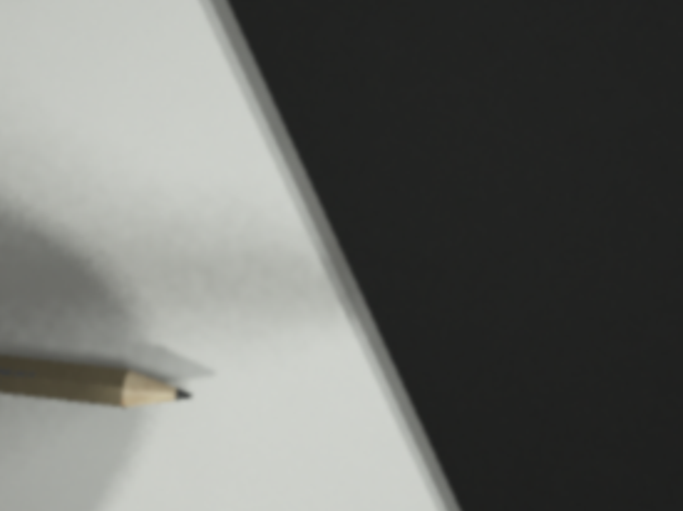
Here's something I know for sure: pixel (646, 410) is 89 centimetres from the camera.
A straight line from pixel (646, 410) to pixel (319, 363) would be 78 centimetres long.
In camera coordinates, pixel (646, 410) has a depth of 89 centimetres.
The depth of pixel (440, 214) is 82 centimetres.
